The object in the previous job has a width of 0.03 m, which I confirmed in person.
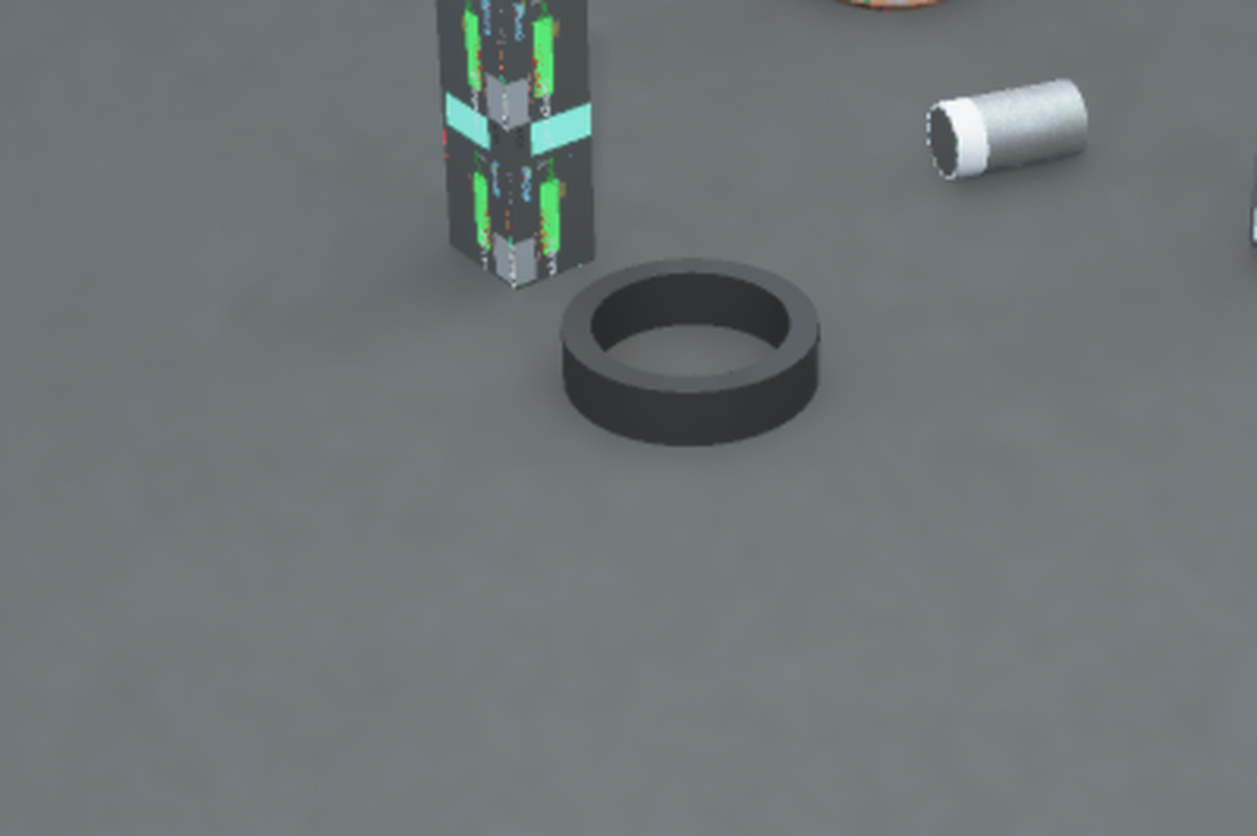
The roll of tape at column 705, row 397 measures 0.1 m across.
